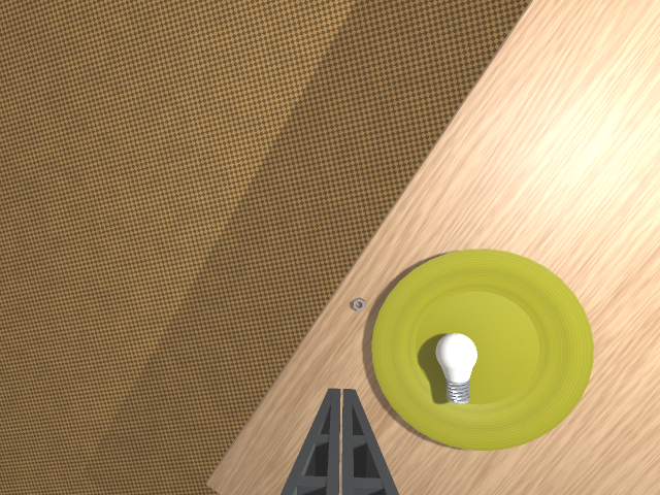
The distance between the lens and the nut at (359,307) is 0.485m.
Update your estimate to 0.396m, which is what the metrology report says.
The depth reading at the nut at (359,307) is 0.396m.
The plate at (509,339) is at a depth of 0.378m.
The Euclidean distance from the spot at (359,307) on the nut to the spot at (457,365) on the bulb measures 0.102m.
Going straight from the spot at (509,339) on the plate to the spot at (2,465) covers 1.706m.
